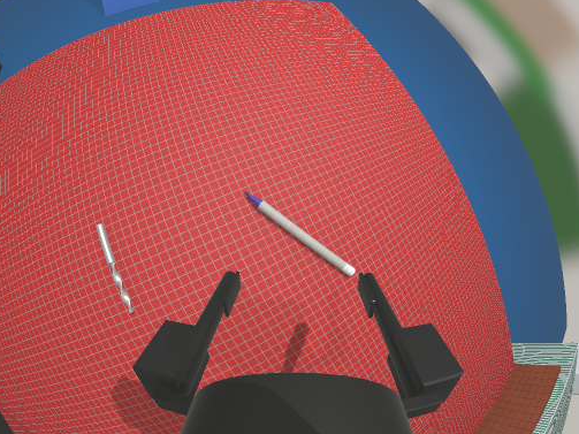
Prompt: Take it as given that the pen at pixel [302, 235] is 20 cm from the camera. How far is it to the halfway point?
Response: 10 cm.

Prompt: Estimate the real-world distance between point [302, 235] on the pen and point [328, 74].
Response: About 20.8 cm.

